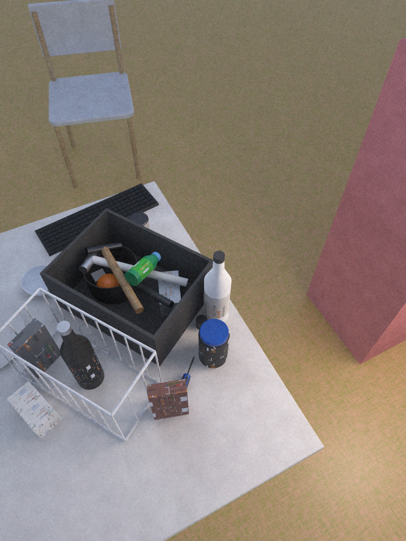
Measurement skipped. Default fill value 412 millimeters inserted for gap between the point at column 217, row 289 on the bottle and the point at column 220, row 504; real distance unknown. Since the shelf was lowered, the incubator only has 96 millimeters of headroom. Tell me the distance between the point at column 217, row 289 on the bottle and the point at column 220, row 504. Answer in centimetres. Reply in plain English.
They're about 52.9 centimeters apart.
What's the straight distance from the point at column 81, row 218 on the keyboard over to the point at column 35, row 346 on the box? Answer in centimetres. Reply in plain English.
Straight line: 57.2 centimeters.
